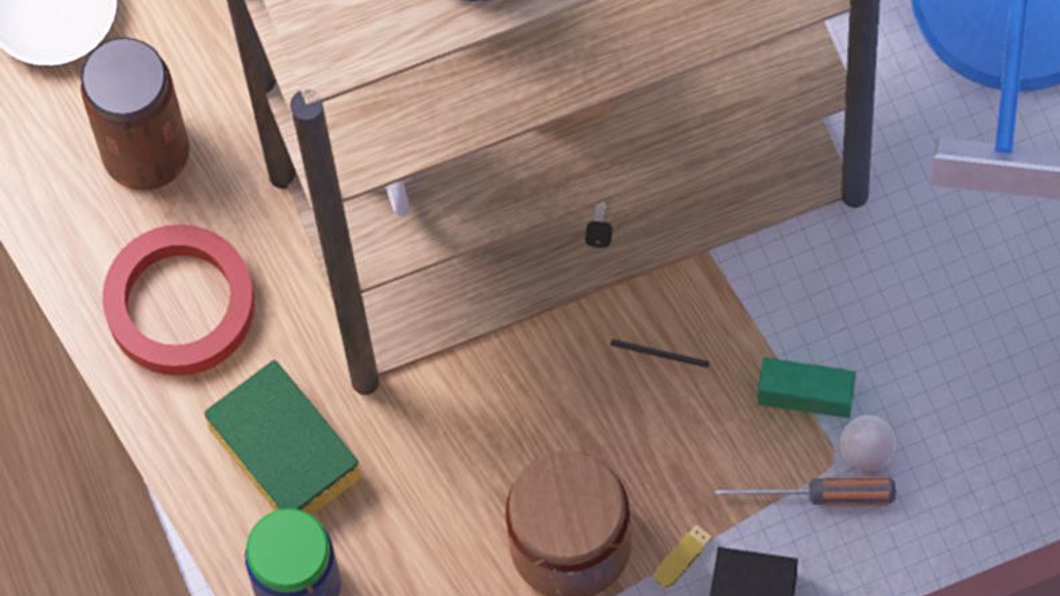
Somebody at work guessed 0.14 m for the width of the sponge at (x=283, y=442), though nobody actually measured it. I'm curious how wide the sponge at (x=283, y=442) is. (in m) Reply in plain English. roughly 0.07 m
